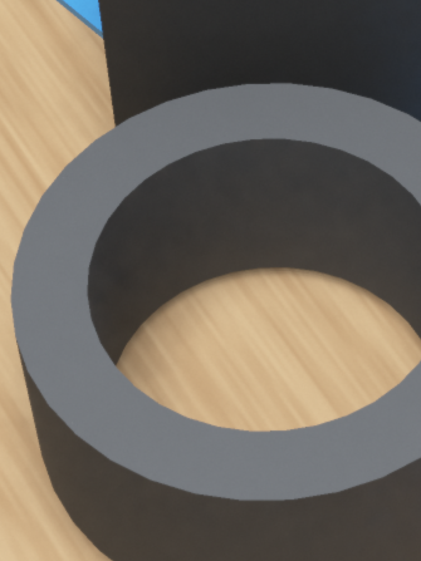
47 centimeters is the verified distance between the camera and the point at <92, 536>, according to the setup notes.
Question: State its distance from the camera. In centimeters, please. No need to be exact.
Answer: 47

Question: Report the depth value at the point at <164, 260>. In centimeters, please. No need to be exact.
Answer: 50

